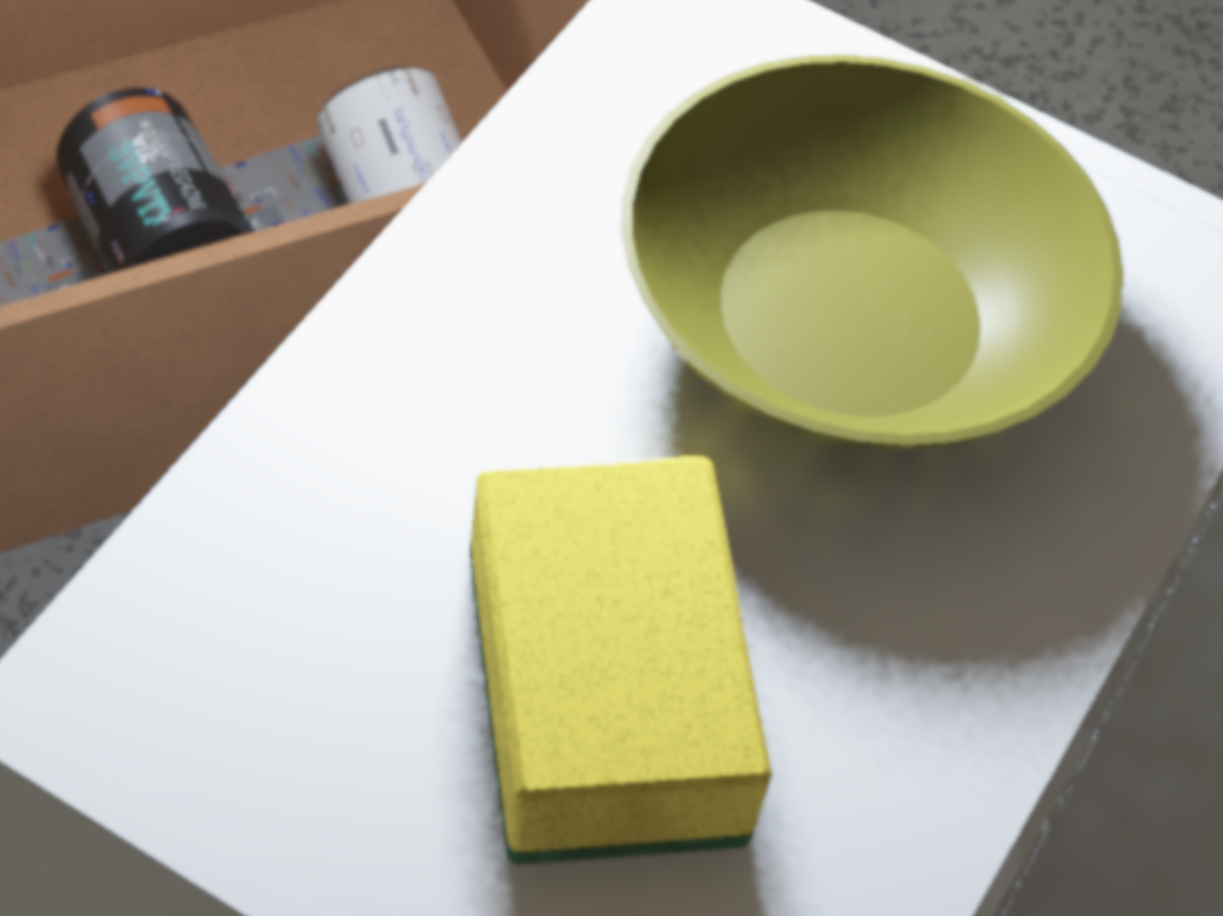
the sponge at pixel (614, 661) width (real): 60 millimeters
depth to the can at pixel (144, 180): 1249 millimeters
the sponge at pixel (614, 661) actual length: 92 millimeters
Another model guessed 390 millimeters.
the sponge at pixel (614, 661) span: 92 millimeters
